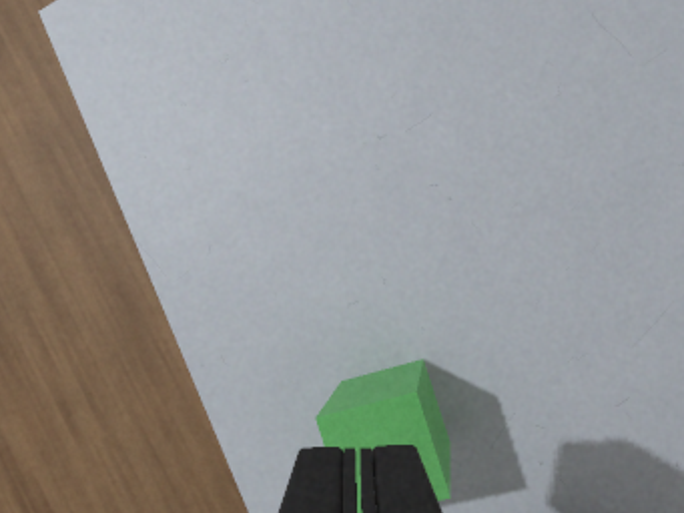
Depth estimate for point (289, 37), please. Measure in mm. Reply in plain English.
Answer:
173 mm or so.
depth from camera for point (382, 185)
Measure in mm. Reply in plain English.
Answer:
169 mm or so.
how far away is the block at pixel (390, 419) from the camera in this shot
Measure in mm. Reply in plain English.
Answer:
Roughly 138 mm.
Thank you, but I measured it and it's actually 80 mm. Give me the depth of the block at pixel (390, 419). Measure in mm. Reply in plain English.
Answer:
The camera is 80 mm from the block at pixel (390, 419).
